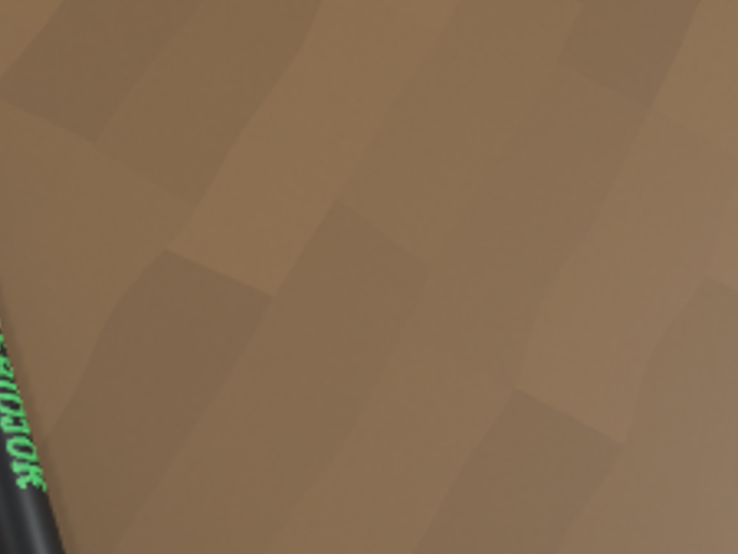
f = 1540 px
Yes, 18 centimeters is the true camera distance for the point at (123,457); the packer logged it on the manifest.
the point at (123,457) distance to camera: 18 centimeters
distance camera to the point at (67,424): 18 centimeters
